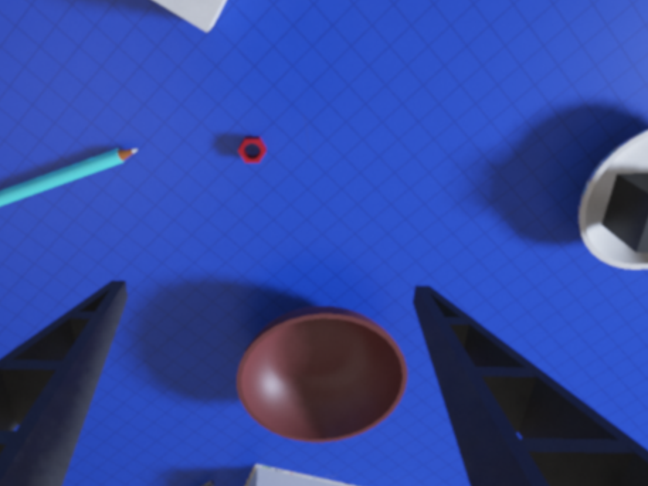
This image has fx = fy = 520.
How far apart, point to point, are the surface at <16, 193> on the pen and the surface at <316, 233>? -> 167 millimetres
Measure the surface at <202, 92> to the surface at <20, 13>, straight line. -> 92 millimetres
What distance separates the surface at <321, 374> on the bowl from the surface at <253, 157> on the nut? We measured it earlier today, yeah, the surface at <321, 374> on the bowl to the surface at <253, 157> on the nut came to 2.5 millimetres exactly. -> I think there's been a mix-up: it looks like 159 millimetres, not 2.5 millimetres.
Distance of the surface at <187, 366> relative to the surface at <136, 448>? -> 90 millimetres
